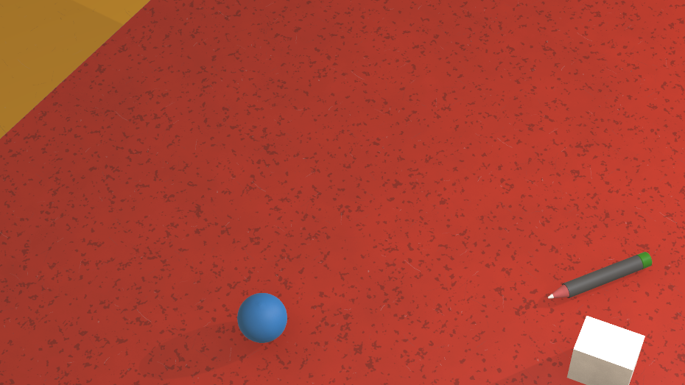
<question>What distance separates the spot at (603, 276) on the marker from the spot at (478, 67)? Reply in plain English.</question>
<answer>Somewhere around 286 mm.</answer>
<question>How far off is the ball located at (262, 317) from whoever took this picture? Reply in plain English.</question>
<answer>I'd say 996 mm.</answer>
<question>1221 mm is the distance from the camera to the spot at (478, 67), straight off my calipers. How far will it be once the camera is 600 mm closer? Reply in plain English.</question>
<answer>That comes to 621 mm.</answer>
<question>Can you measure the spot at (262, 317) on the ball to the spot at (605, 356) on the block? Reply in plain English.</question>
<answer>I get 284 mm.</answer>
